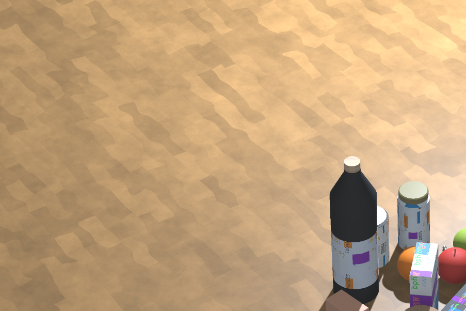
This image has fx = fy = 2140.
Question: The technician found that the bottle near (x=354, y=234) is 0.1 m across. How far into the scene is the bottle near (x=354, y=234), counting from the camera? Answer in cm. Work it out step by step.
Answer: True span ≈ 10.0 cm (your figure)
Edge pixels: (330, 231), (377, 229)
Span in pixels = √((377 − 330)² + (231 − 229)²) = 47 px
Distance from the camera = focal length × true span ÷ span in pixels = 2140 × 10.0 ÷ 47 = 455.3 cm
